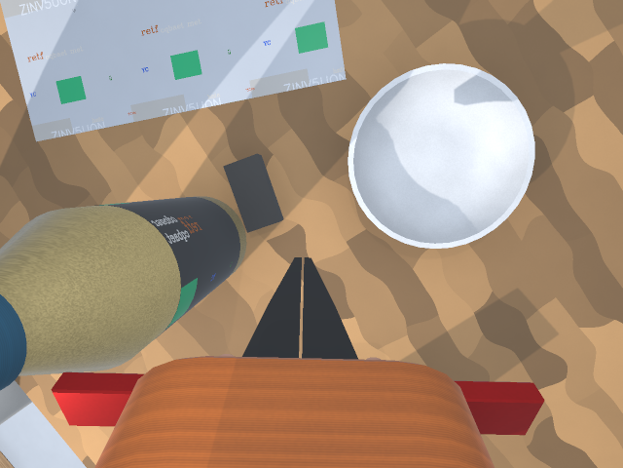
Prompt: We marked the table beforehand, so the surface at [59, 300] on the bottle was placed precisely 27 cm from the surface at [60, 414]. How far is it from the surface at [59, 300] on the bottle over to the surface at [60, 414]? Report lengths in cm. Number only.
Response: 27

